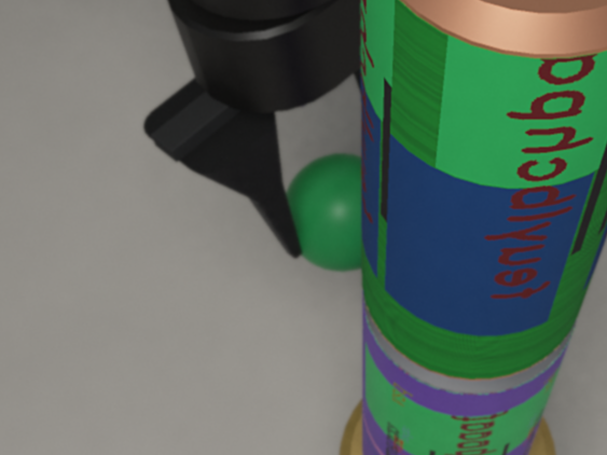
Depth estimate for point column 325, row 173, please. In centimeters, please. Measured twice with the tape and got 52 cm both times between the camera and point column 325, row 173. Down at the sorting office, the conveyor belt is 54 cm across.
52 centimeters
